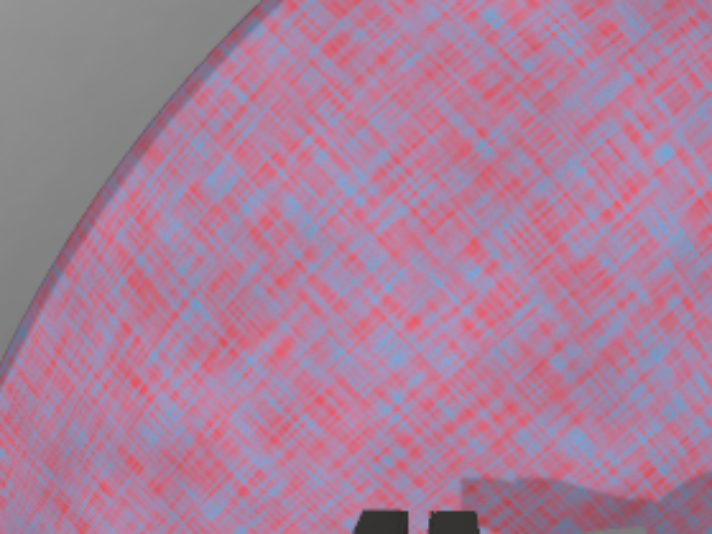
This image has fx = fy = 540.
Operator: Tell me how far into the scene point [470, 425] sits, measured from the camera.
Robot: 14.3 centimeters
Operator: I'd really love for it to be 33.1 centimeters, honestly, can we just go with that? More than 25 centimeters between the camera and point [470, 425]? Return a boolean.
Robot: false
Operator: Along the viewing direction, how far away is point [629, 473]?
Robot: 13.5 centimeters
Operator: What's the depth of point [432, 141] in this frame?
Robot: 13.8 centimeters
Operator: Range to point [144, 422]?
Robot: 16.4 centimeters
